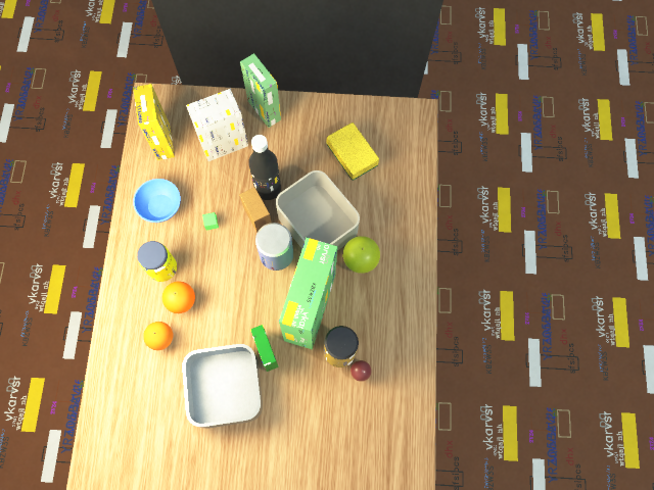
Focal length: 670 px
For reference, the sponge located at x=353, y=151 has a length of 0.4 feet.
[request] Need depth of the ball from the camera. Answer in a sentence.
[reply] The distance from the camera to the ball is 4.7 feet.
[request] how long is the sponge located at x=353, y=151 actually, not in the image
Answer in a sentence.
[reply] The overall length of the sponge located at x=353, y=151 works out to 0.4 feet.
